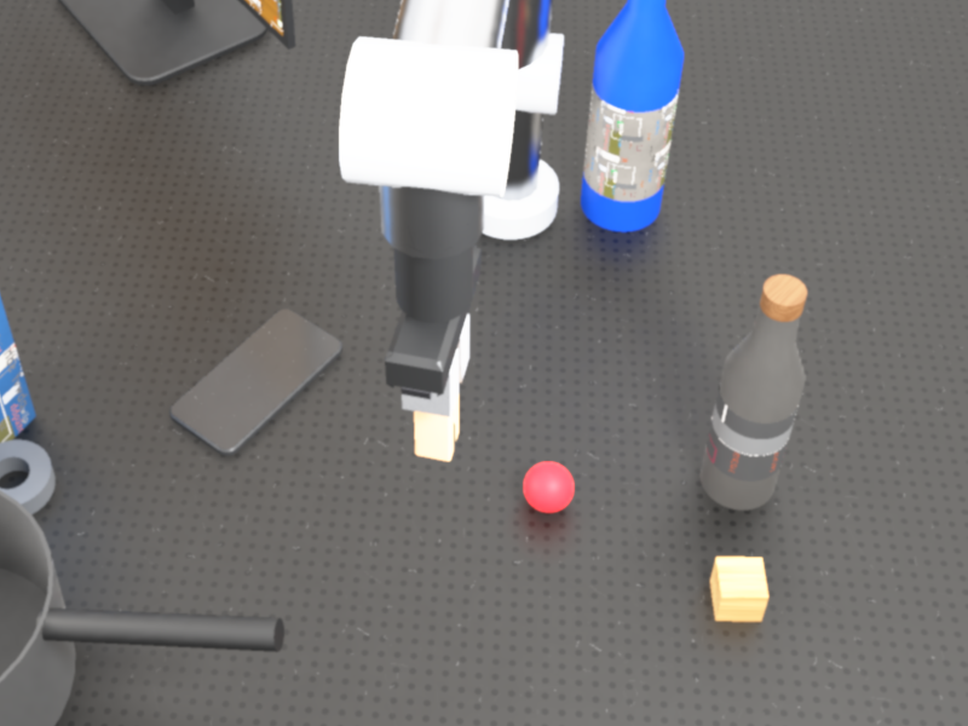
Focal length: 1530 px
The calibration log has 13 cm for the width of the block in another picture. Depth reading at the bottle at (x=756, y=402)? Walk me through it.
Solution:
Physical span ≈ 5.8 cm
Opposite edges: (720, 382), (799, 400)
Span in the image = √((799 - 720)² + (400 - 382)²) = 81 px
Depth = focal length × physical span / span in the image = 1530 × 5.8 / 81 = 109.6 cm
